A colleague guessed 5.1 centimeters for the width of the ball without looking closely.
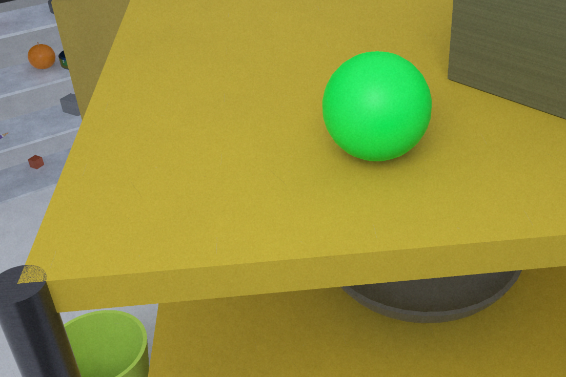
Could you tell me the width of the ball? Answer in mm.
About 38 millimeters across.
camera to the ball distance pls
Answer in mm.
Somewhere near 231 millimeters.
